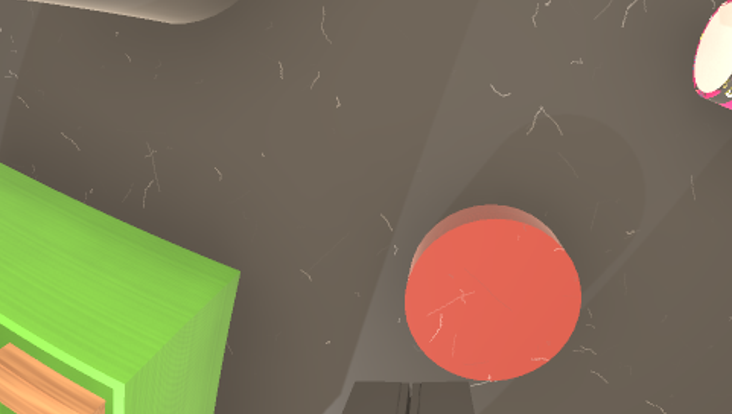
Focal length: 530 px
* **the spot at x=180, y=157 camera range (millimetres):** 177
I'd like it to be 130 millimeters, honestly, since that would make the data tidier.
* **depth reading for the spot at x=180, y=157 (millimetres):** 177
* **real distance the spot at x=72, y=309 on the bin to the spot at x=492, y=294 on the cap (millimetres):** 119
